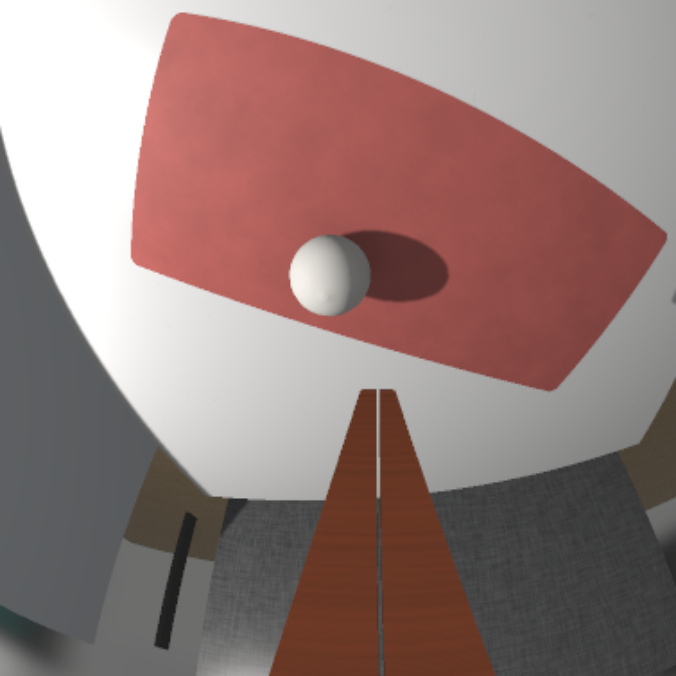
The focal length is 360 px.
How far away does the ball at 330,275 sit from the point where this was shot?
In camera coordinates, the ball at 330,275 has a depth of 22.9 centimeters.

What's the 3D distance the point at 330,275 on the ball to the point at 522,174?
From the point at 330,275 on the ball to the point at 522,174 it is 16 centimeters.

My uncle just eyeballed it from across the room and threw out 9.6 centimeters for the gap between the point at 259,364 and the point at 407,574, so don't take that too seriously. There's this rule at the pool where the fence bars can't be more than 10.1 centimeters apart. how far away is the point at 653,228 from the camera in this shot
The camera sees the point at 653,228 at a depth of 22.8 centimeters.

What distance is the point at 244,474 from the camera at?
Seen from the camera, the point at 244,474 lies at a depth of 51.9 centimeters.

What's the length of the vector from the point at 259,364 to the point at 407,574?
The 3D distance between the point at 259,364 and the point at 407,574 comes to 31.2 centimeters.

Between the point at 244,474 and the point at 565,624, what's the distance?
A string stretched from the point at 244,474 to the point at 565,624 would measure 54.9 centimeters.

